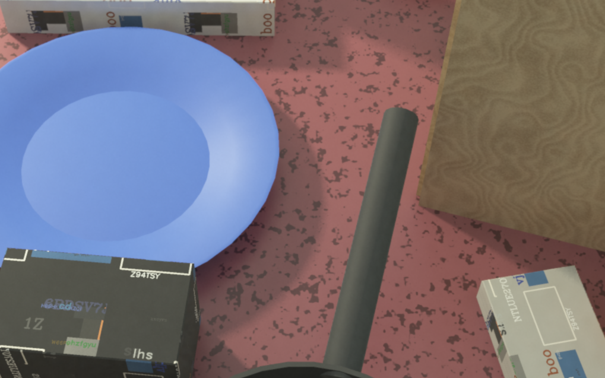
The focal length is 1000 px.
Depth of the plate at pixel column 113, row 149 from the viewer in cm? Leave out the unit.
74
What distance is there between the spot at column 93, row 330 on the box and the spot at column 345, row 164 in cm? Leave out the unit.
24.8
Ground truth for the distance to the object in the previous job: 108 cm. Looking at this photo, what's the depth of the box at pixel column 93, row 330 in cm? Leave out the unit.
57.6
